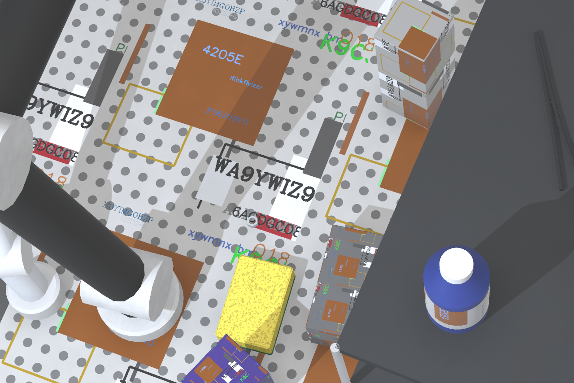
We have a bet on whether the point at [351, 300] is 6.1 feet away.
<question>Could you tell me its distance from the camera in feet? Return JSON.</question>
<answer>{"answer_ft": 5.7}</answer>
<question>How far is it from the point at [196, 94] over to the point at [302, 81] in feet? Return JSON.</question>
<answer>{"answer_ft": 0.5}</answer>
